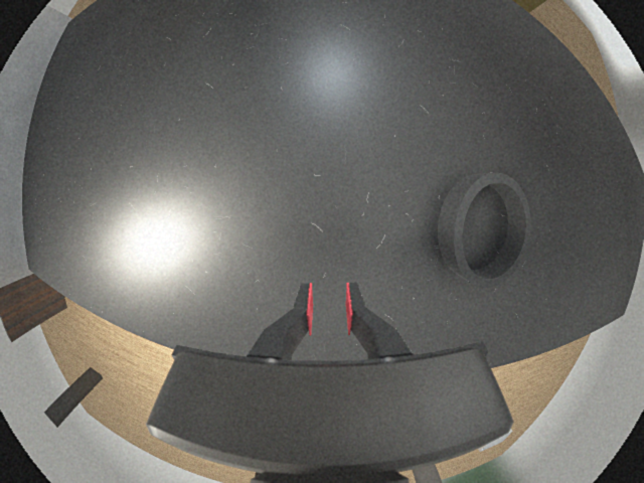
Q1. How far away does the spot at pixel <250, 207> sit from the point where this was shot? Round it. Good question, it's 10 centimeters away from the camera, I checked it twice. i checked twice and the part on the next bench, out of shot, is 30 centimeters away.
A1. The answer is 10 centimeters.

